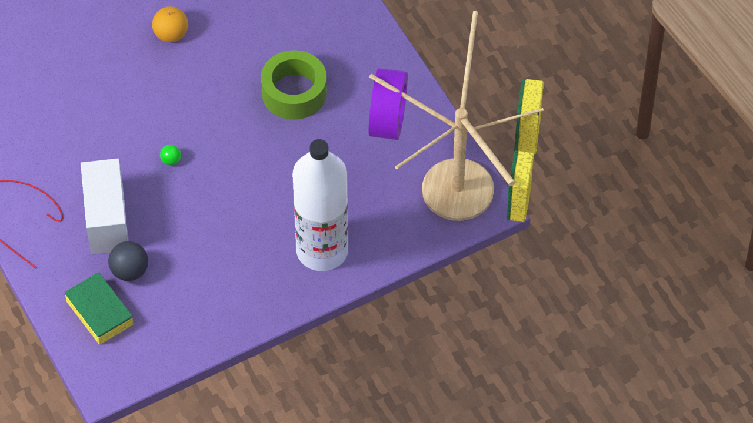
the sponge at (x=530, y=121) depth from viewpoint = 4.65 meters
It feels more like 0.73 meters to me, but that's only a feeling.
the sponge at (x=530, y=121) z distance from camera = 4.65 meters
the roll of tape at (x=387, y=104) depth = 4.63 meters
